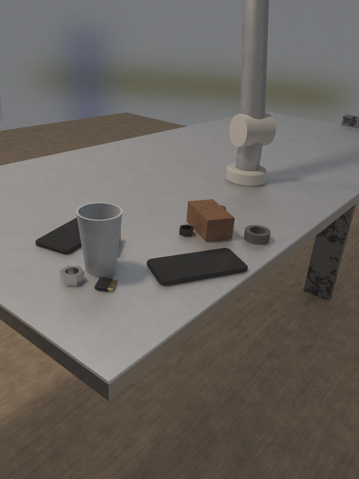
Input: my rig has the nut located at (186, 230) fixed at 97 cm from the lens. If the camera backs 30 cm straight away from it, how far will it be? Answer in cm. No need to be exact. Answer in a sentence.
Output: That comes to 127 cm.
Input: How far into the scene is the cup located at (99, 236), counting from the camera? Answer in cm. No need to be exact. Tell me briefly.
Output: 76 cm.
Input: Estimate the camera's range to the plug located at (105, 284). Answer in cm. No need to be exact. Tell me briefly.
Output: 77 cm from the camera.
